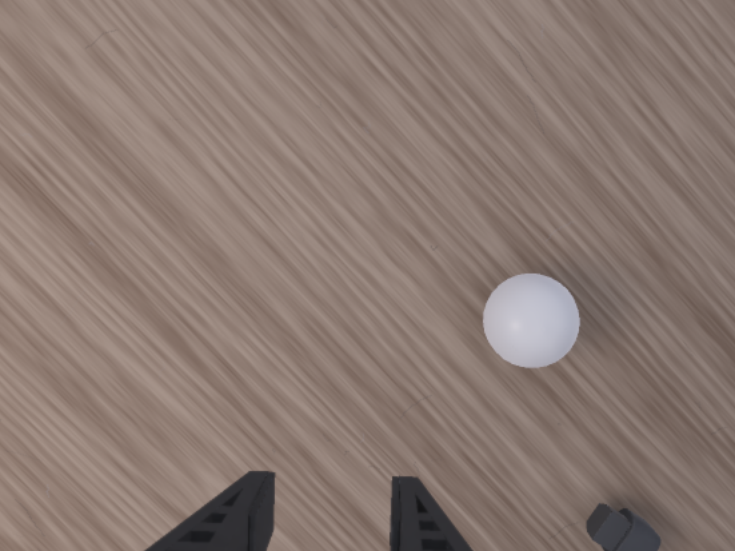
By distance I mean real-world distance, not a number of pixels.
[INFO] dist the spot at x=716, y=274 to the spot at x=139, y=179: 0.282 meters
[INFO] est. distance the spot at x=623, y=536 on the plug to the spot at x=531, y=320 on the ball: 0.124 meters
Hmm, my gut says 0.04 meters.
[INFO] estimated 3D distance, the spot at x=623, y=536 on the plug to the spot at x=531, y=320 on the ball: 0.124 meters
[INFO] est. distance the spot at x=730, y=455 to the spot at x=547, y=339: 0.133 meters
